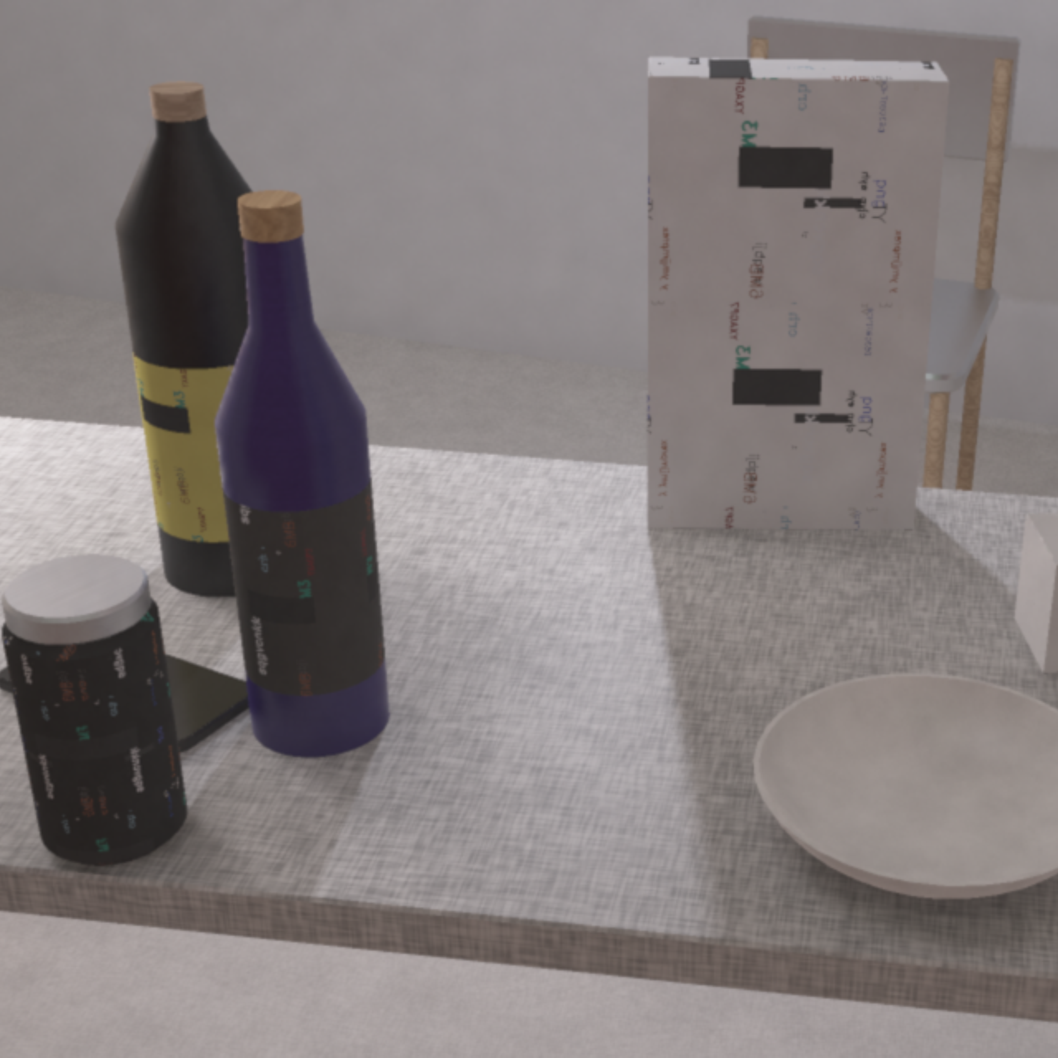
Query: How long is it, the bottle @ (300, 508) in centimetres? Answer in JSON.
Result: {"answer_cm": 30.6}
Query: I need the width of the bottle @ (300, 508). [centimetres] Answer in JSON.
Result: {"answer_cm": 7.3}
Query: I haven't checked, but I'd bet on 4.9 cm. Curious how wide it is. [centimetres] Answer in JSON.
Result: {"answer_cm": 7.3}
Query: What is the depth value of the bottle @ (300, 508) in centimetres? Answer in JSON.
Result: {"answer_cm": 88.7}
